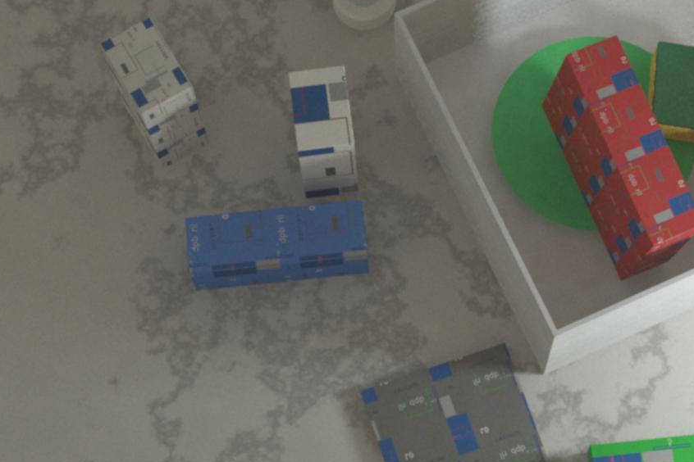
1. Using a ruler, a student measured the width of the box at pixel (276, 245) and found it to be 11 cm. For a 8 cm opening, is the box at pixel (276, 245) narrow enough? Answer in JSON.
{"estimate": false}
